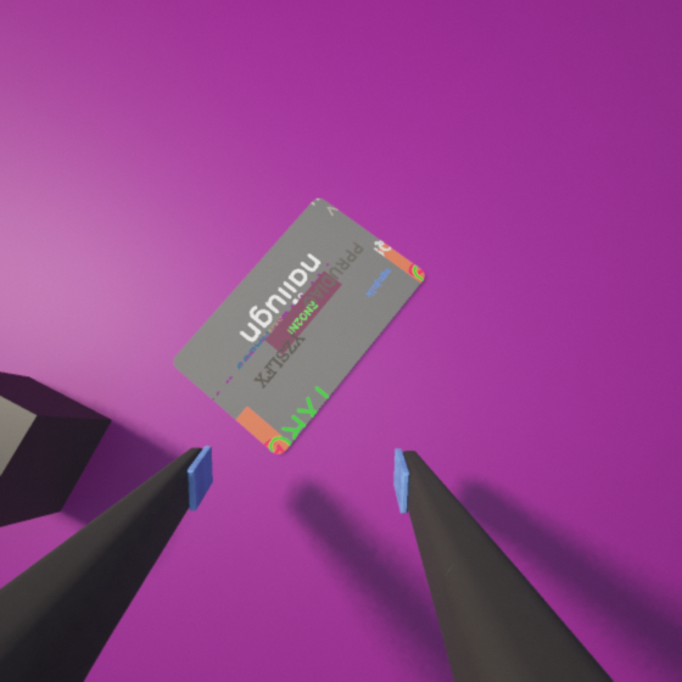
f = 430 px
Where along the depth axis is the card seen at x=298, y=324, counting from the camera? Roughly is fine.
16 cm

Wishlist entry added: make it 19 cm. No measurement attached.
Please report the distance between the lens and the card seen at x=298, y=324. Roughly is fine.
16 cm

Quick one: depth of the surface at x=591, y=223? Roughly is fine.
16 cm

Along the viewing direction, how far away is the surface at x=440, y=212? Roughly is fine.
17 cm

